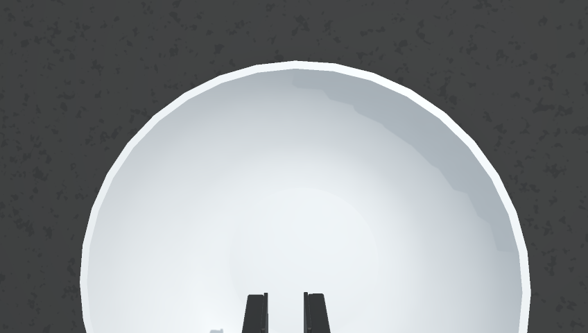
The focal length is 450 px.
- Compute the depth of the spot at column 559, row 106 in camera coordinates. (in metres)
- 0.206m
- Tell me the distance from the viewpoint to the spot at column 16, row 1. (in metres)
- 0.229m
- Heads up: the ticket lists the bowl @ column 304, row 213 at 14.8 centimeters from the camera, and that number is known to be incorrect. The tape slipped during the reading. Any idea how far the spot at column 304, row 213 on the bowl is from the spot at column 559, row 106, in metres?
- 0.129m
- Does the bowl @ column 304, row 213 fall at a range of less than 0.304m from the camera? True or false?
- True
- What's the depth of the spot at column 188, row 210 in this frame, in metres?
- 0.209m
